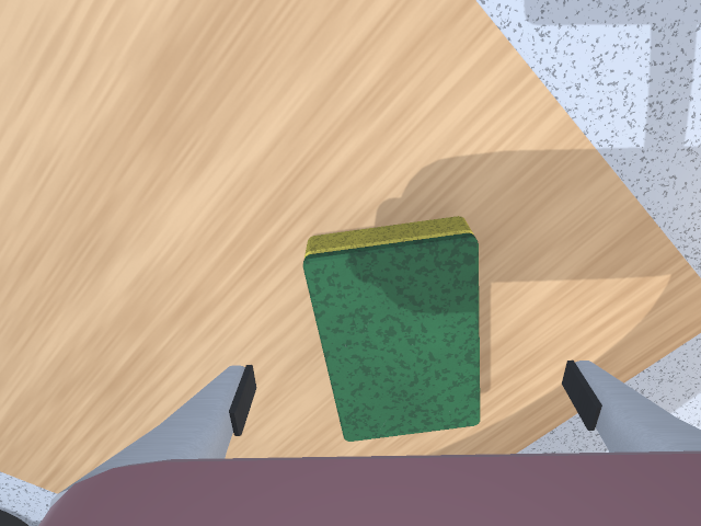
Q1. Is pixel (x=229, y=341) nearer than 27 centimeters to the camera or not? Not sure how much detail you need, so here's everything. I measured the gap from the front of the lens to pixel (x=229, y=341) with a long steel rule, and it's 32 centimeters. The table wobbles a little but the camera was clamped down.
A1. no

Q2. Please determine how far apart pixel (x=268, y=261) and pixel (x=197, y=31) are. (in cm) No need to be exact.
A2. ~13 centimeters

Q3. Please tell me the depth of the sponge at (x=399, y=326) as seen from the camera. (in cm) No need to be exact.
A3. ~27 centimeters

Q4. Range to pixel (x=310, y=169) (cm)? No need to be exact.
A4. ~26 centimeters

